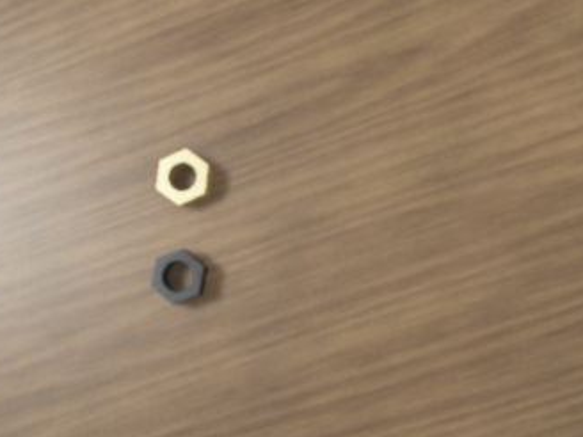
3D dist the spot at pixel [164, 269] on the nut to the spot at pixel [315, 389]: 9.9 cm.
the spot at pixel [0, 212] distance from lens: 37.3 cm.
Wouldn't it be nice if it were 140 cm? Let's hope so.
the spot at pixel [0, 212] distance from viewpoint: 37.3 cm.
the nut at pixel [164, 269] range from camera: 35.1 cm.
